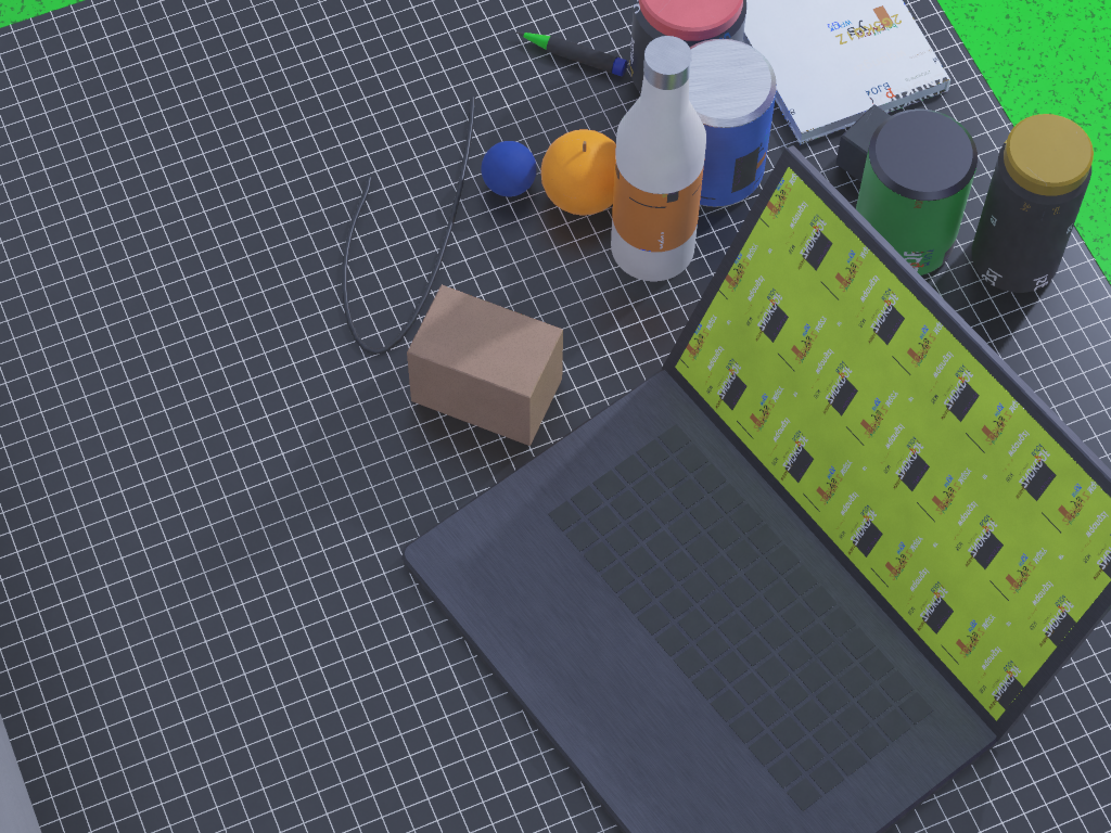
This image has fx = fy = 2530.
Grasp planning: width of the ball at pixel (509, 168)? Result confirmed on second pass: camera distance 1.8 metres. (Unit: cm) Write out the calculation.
Distance = 180.0 cm (given)
Opposite edges: (482, 168), (536, 168)
Apparent size = 536 - 482 = 54 px
Physical size = distance * apparent size / focal length = 180.0 * 54 / 2530 = 3.8 cm
